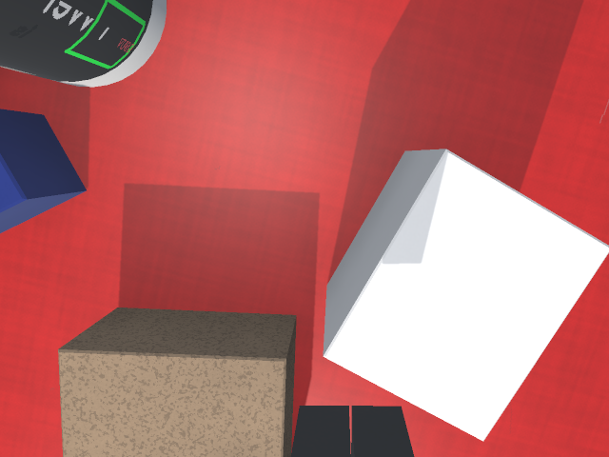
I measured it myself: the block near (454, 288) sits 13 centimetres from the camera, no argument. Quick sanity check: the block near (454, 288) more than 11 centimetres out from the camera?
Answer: yep
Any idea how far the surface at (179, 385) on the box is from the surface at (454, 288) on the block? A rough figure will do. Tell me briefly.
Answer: 10 centimetres
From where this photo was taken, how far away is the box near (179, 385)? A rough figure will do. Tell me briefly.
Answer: 17 centimetres from the camera.
